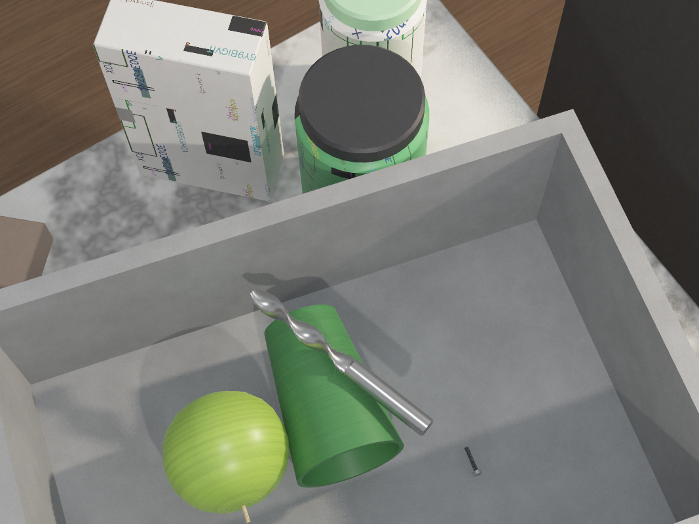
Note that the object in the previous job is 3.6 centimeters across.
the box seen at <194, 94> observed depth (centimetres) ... 71.6
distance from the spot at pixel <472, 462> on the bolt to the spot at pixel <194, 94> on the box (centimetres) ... 28.4
